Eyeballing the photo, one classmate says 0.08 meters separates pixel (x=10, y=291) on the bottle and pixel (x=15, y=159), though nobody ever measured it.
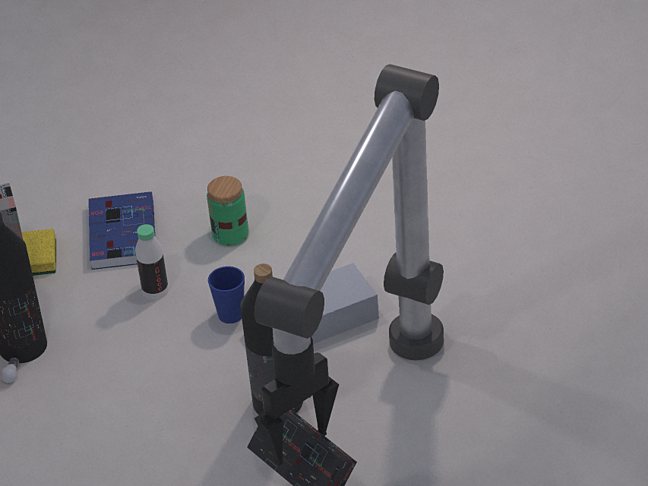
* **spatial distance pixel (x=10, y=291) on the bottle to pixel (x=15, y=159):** 0.61 meters
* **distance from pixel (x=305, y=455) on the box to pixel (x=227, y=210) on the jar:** 0.7 meters
